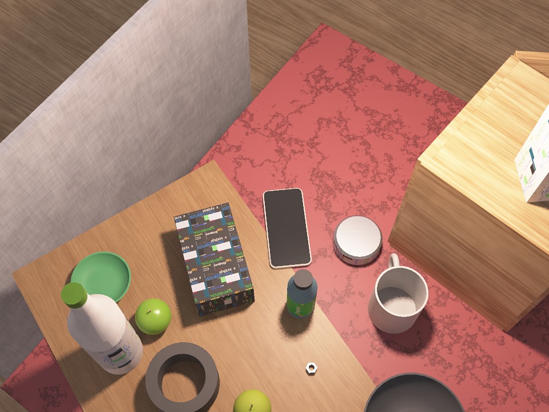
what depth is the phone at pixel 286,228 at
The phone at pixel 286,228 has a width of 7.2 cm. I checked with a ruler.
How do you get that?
Real size ≈ 7.2 cm (your figure)
Opposite edges: (266, 230), (306, 226)
Size in the image = sqrt((306 - 266)^2 + (230 - 226)^2) = 40 px
Focal length ≈ 690 px
Depth = focal length * real size / size in the image = 690 * 7.2 / 40 = 124.2 cm
